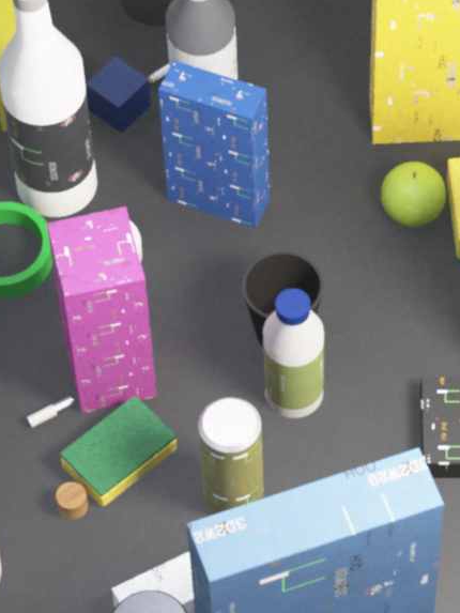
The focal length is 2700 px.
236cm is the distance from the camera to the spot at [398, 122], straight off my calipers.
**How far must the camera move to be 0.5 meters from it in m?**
1.86 meters.

